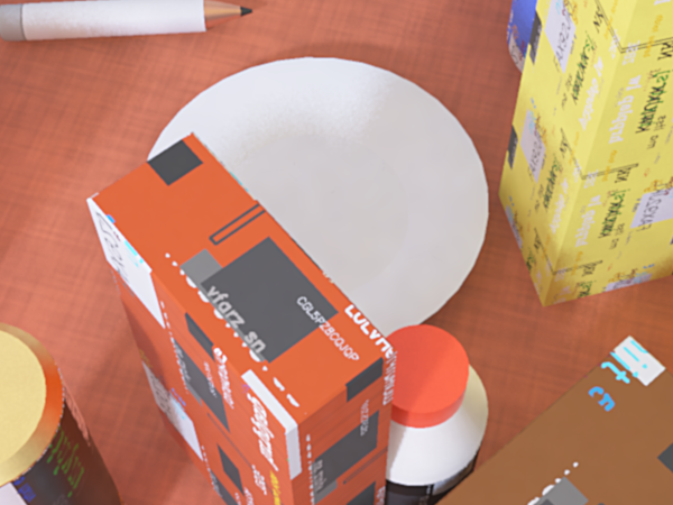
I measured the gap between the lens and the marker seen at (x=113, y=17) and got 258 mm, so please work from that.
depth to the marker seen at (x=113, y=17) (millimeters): 258
